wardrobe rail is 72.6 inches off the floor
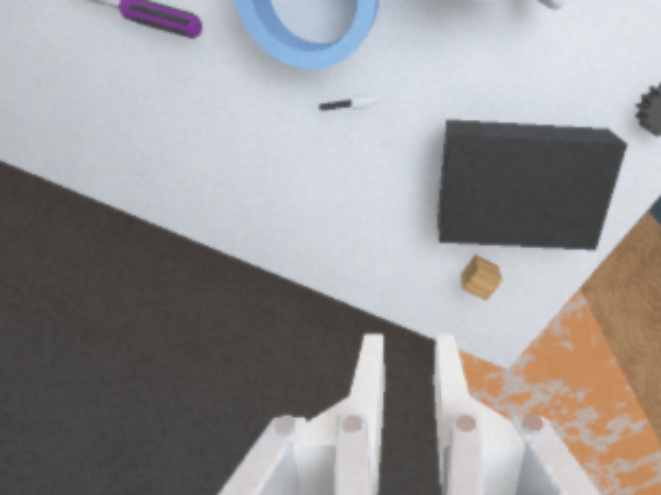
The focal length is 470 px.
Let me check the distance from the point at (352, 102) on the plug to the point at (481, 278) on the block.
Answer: It's about 8.3 inches.
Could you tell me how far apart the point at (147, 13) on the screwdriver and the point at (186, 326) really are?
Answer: Around 14.4 inches.
